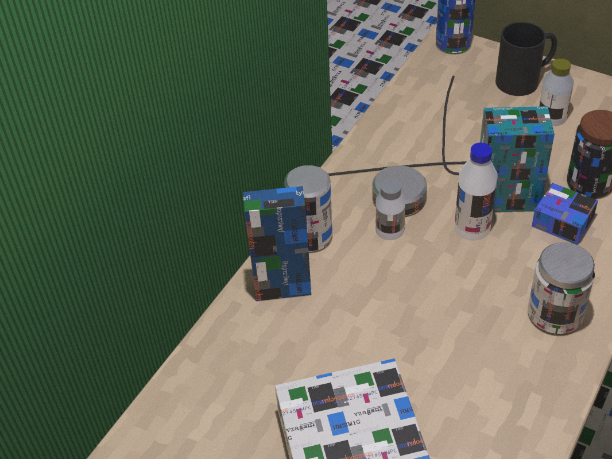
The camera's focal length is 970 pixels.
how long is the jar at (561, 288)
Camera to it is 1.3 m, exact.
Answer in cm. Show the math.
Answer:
Distance ≈ 130.0 cm (from the question)
Endpoints: (549, 332), (572, 243)
Span in pixels = √((572 - 549)² + (332 - 243)²) = 92 px
True span = distance × span in pixels / focal length = 130.0 × 92 / 970 = 12.3 cm
